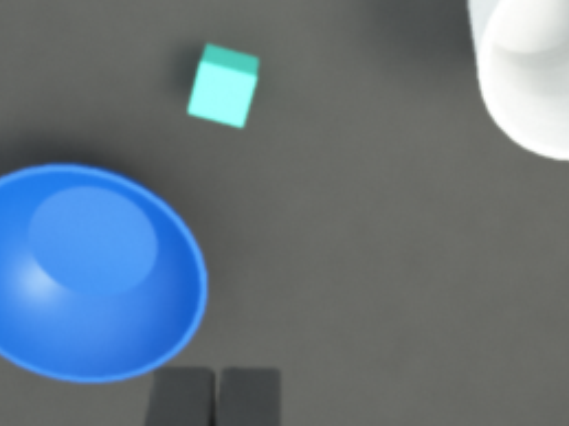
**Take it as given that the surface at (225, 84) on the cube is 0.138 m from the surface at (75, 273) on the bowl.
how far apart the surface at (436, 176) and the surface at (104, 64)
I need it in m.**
Straight line: 0.163 m.

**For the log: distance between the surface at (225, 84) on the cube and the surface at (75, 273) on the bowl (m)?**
According to the information above, 0.138 m.

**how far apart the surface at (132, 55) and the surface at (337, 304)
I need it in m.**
Straight line: 0.165 m.

